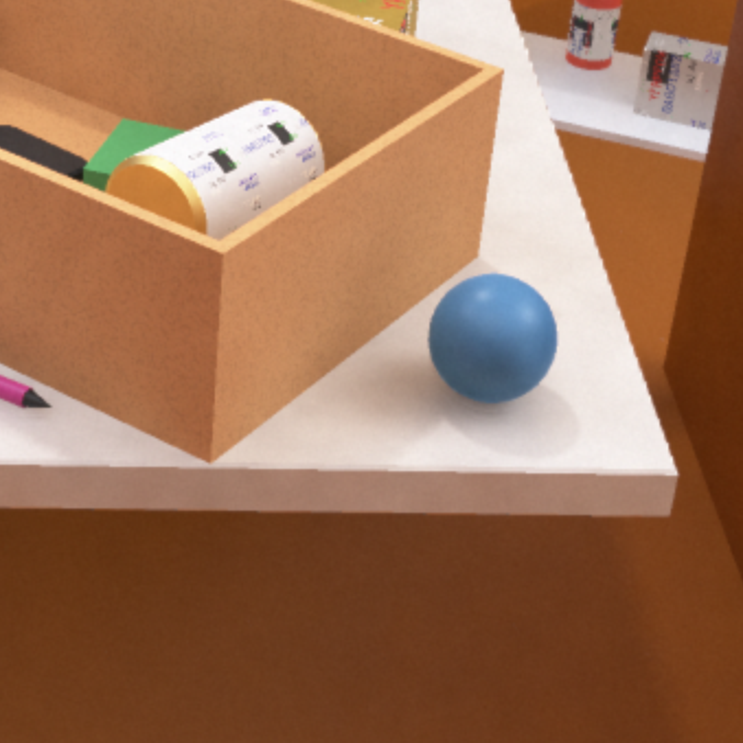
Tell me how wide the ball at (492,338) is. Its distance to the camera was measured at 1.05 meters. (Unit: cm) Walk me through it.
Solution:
Distance = 105.0 cm (given)
Edge pixels: (428, 338), (557, 338)
Size in pixels = 557 - 428 = 129 px
Focal length ≈ 2070 px
Physical size = distance × size in pixels / focal length = 105.0 × 129 / 2070 = 6.5 cm
